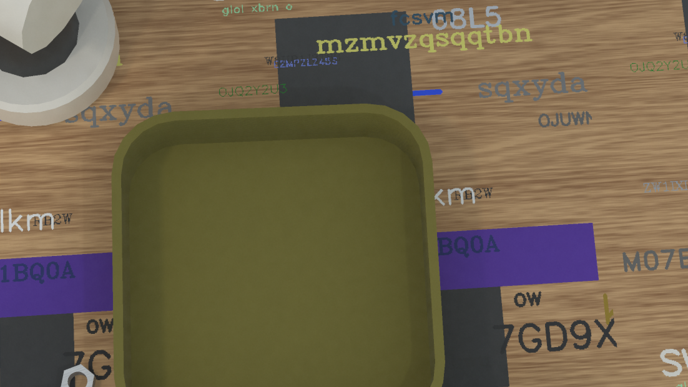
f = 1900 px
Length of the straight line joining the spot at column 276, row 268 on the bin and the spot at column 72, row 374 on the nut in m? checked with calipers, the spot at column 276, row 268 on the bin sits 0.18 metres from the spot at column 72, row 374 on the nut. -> 0.18 metres
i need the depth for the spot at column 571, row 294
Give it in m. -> 1.51 metres
